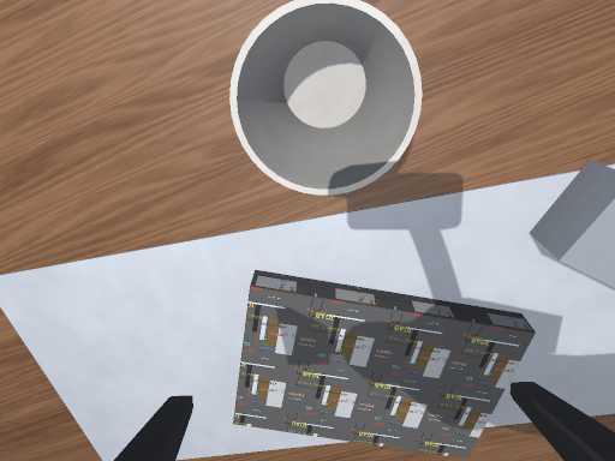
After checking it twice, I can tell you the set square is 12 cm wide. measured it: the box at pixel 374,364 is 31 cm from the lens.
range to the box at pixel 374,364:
31 cm.
